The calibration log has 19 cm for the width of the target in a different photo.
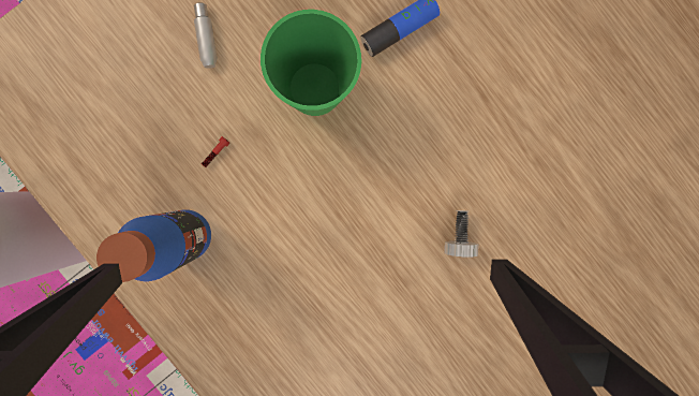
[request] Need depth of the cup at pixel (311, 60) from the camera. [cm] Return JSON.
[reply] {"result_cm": 38.6}
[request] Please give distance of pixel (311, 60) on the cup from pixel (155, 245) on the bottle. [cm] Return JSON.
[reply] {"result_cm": 20}
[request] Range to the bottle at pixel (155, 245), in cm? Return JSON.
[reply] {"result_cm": 29.2}
